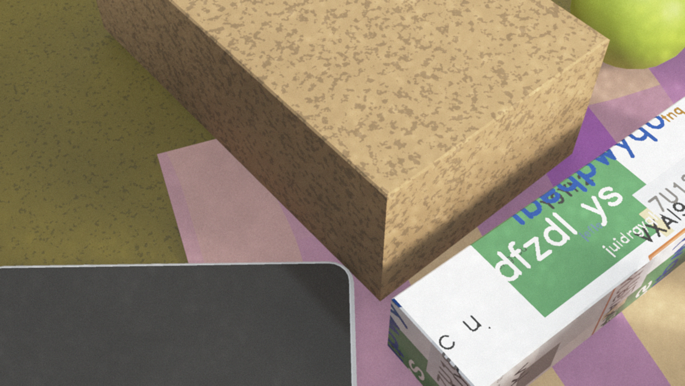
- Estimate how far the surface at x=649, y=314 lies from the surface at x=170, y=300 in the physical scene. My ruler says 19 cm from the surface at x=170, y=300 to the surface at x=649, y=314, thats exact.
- 19 cm
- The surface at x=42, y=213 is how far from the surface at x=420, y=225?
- approximately 16.8 cm
